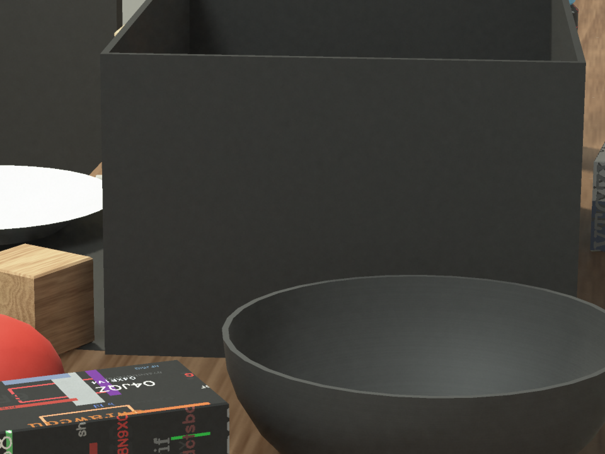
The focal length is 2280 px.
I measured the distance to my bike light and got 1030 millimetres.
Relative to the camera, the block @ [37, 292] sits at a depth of 1244 millimetres.
